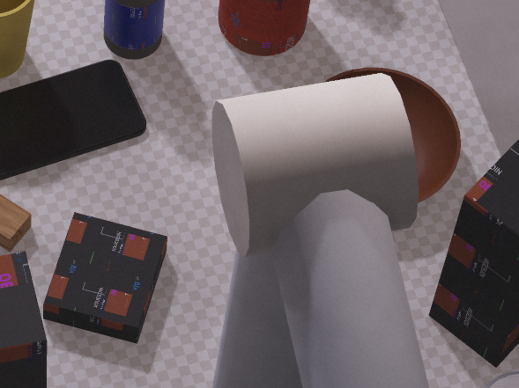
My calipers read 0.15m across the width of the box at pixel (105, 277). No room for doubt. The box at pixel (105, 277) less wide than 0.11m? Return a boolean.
false
